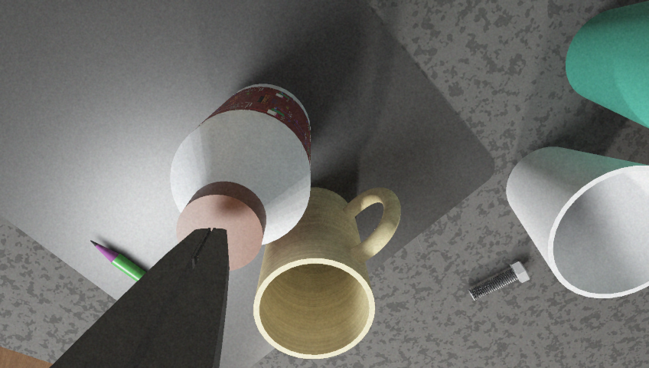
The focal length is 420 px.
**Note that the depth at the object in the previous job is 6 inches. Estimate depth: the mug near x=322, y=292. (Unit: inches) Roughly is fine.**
11

